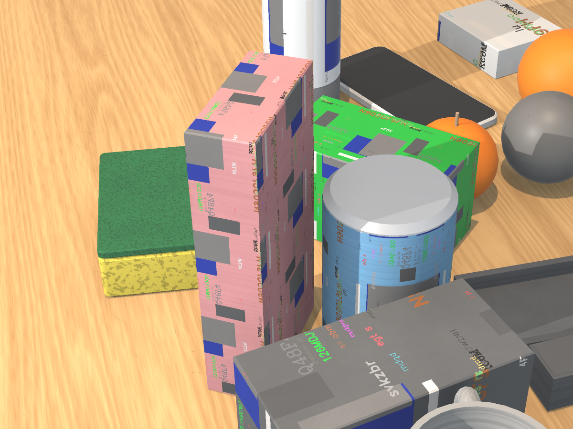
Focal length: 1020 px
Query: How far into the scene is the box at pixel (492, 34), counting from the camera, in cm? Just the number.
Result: 87.6
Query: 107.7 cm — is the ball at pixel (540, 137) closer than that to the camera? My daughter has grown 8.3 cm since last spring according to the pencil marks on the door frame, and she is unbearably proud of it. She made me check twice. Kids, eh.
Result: Yes
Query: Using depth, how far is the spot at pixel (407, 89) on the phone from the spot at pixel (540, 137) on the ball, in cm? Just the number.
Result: 16.6
